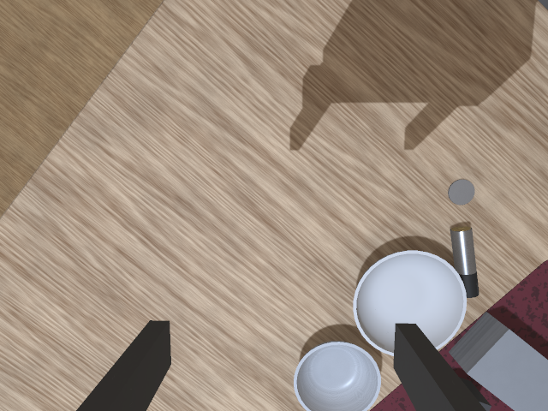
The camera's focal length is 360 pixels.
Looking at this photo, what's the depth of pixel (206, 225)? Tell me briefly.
Looks like 34.6 cm.
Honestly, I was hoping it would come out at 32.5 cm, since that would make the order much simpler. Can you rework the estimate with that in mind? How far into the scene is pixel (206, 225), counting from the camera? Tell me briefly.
Pixel (206, 225) sits about 34.6 cm away.
